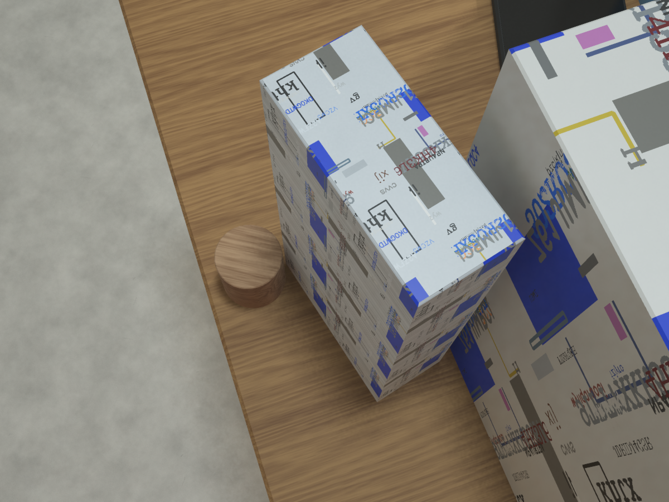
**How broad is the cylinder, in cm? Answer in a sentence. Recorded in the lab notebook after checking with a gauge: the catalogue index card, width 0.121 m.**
The span of the cylinder from edge to edge is 3.1 cm.

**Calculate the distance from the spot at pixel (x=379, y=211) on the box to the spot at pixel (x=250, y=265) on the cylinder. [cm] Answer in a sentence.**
Going straight from the spot at pixel (x=379, y=211) on the box to the spot at pixel (x=250, y=265) on the cylinder covers 15.6 cm.

